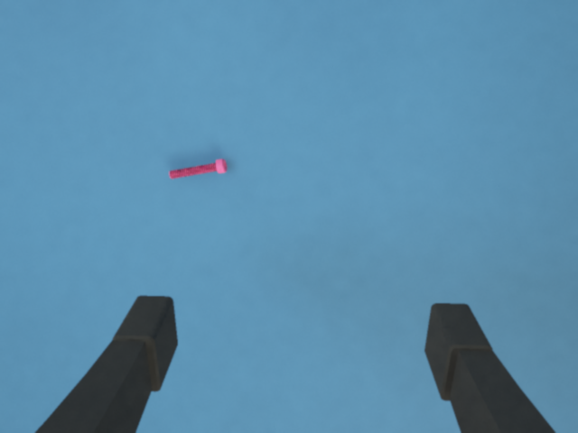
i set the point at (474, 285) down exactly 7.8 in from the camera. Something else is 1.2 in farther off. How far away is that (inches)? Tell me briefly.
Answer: It works out to 9 in.
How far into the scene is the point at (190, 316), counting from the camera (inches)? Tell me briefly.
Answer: It's 8.6 in away.
